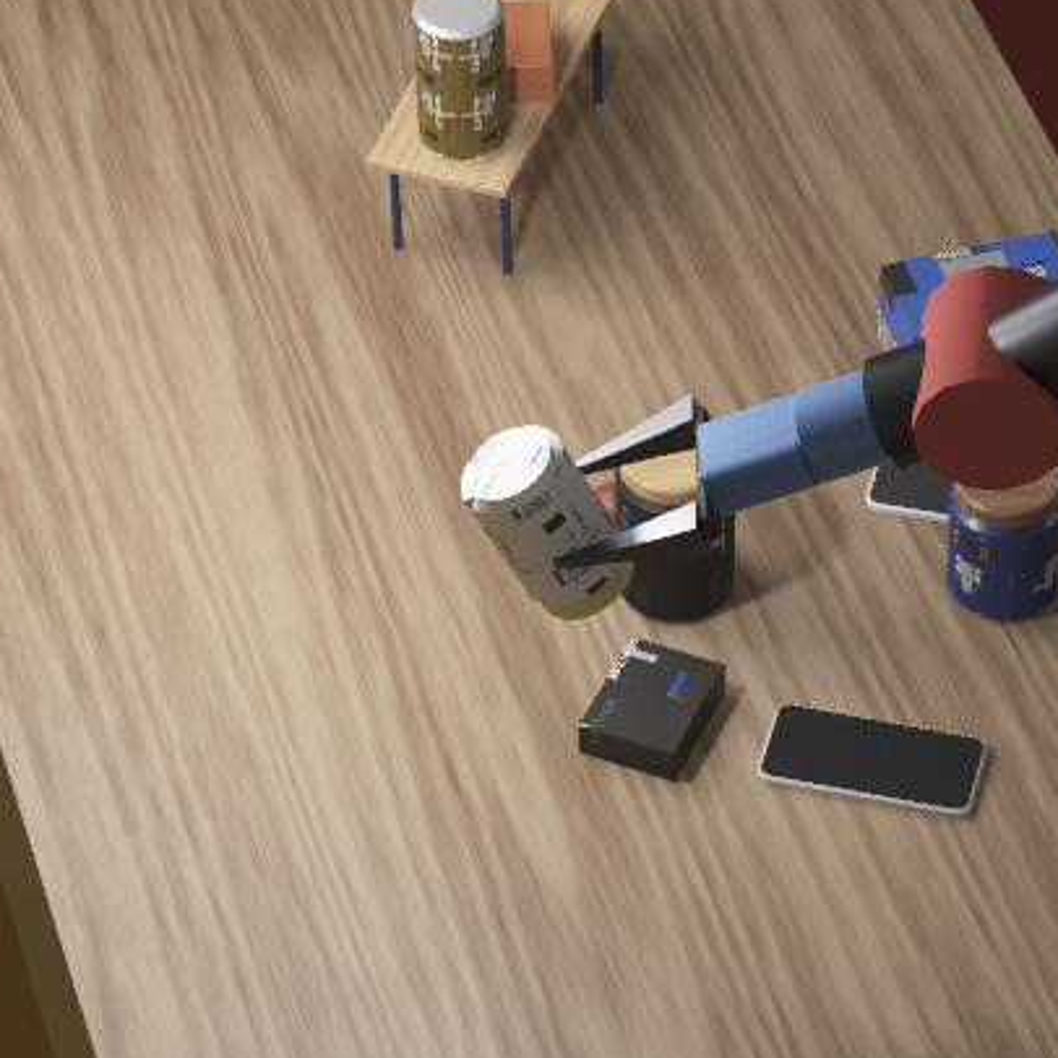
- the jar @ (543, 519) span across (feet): 0.2
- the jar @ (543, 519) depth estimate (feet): 10.3
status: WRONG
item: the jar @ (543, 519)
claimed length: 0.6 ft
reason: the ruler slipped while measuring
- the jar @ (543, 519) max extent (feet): 0.4
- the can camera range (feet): 12.3
